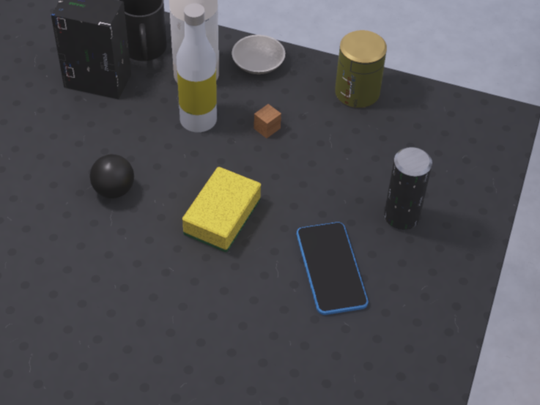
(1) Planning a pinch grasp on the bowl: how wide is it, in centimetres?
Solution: Width-wise, the bowl comes in at 9 cm.
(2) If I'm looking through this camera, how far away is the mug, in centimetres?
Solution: The mug sits 171 cm from the camera.
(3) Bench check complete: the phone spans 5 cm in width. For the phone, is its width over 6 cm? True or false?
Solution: False
